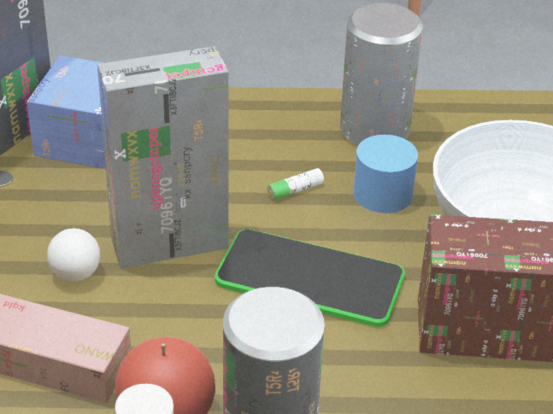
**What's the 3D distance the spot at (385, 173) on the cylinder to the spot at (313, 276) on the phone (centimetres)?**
Approx. 11.4 cm

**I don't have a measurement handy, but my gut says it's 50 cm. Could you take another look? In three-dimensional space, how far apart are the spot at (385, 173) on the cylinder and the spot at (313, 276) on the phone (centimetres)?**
Approx. 11.4 cm

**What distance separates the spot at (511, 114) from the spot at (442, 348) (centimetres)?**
Approx. 32.8 cm

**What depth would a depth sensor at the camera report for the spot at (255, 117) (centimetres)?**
Approx. 116.8 cm

